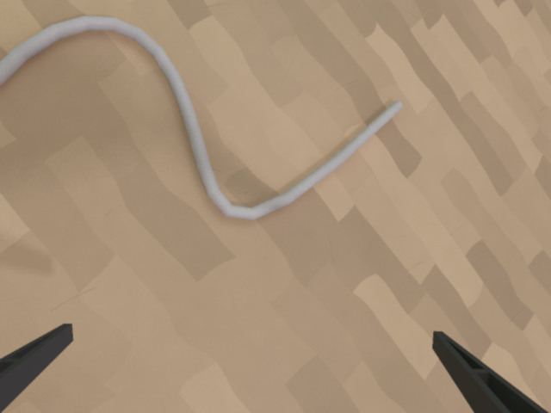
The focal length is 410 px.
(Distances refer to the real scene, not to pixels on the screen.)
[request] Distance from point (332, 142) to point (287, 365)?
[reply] 4.3 in
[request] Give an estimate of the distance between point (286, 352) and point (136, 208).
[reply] 3.5 in
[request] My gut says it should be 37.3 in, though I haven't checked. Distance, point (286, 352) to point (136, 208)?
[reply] 3.5 in
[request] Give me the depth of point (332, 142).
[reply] 8.1 in
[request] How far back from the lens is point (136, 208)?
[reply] 6.4 in
